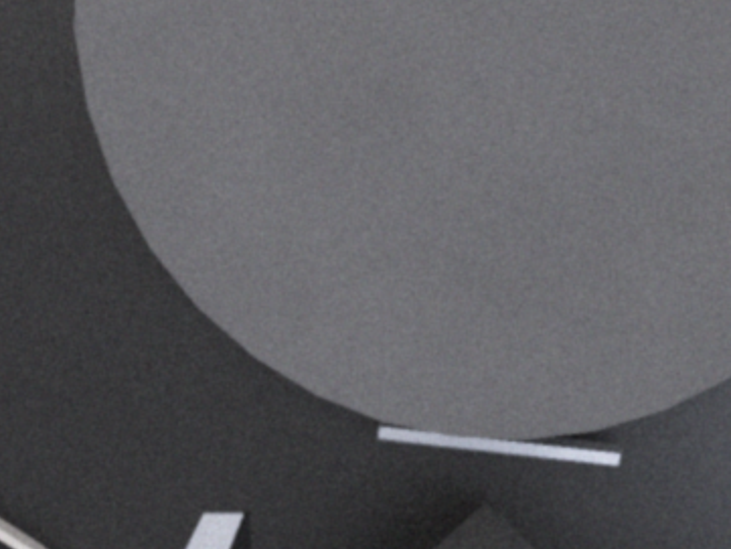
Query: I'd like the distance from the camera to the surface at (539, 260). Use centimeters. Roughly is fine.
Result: 29
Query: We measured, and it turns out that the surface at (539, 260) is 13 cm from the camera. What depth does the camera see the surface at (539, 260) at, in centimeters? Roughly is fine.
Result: 13
